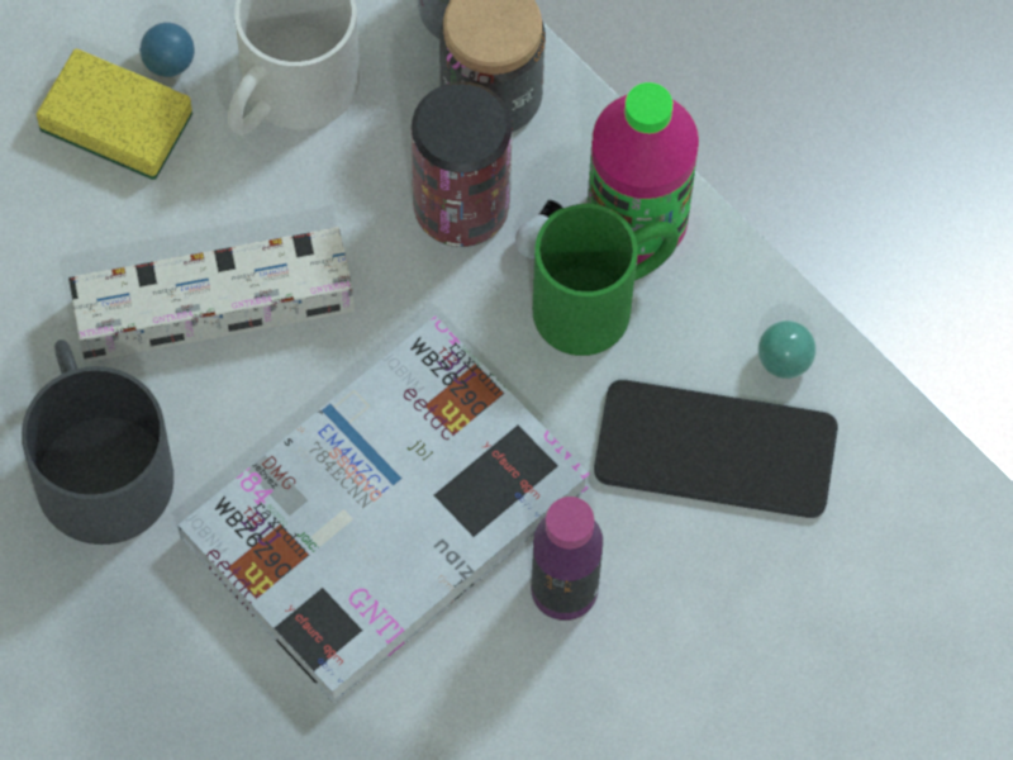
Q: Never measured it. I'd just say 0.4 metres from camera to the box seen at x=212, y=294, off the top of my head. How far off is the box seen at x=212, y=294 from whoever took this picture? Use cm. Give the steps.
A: Physical size ≈ 5.7 cm
Endpoints: (204, 253), (220, 336)
Apparent size = √((220 − 204)² + (336 − 253)²) = 85 px
Focal length ≈ 3640 px
Depth = focal length × physical size / apparent size = 3640 × 5.7 / 85 = 244.1 cm
